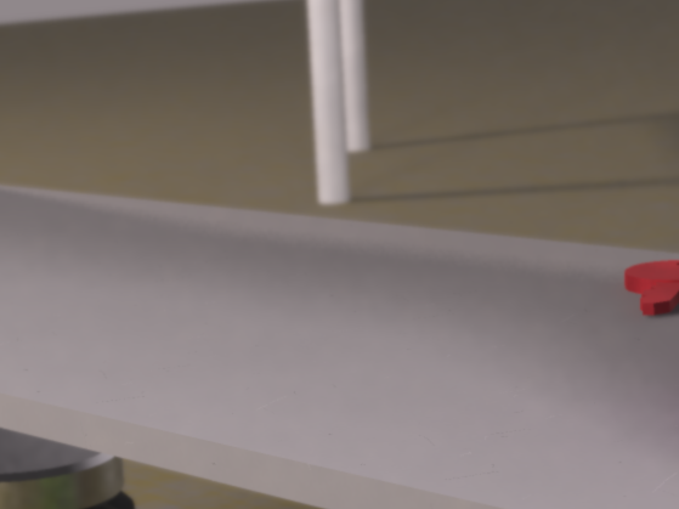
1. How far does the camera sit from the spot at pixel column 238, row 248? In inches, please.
19.8 in
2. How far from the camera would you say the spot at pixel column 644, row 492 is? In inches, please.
11 in
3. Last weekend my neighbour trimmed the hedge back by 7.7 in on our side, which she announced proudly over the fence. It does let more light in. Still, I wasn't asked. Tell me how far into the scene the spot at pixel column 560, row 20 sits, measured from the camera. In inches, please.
166.1 in
